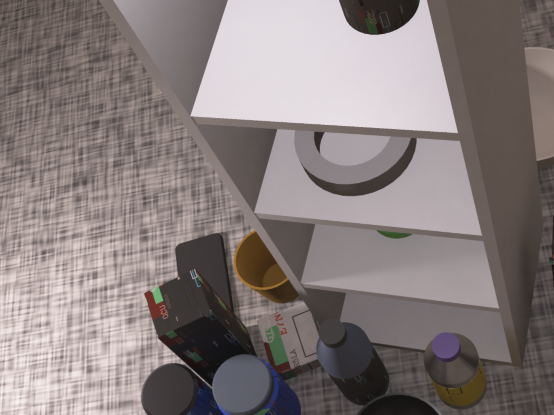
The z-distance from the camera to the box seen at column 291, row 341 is 124.6 cm.
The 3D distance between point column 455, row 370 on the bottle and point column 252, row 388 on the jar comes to 23.1 cm.
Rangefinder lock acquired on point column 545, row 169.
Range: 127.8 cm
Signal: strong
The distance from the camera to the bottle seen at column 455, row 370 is 107.1 cm.
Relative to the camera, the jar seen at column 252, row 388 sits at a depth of 111.4 cm.
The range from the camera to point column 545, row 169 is 127.8 cm.
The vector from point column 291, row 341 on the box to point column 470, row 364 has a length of 25.3 cm.
